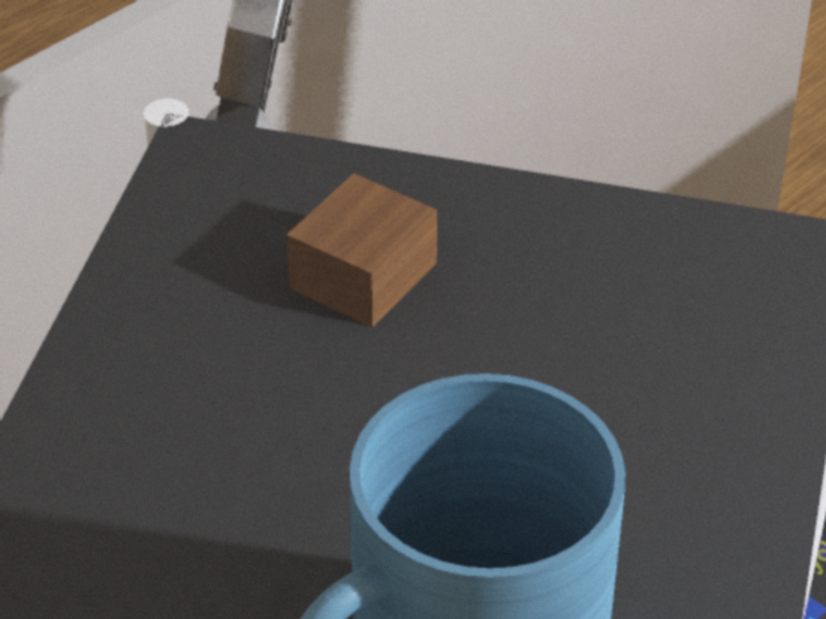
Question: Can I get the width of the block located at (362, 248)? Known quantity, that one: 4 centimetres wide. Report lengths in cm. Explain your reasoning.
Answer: Physical size ≈ 4.0 cm (from the question)
Answer: 4.0 cm
